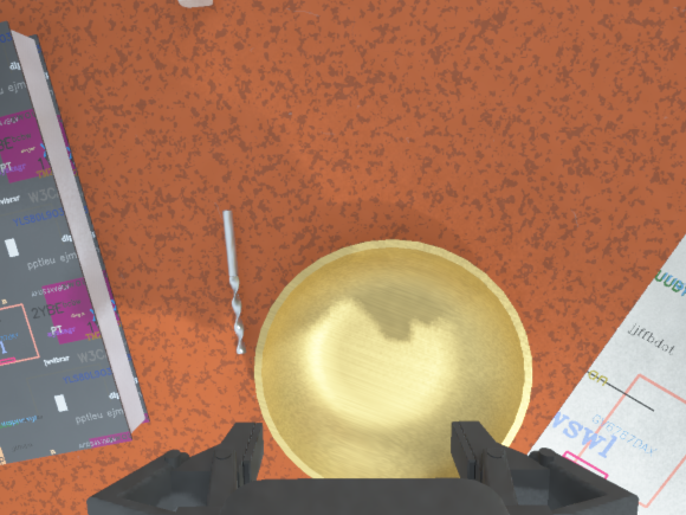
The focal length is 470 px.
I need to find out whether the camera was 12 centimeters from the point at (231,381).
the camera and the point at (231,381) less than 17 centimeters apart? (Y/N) N
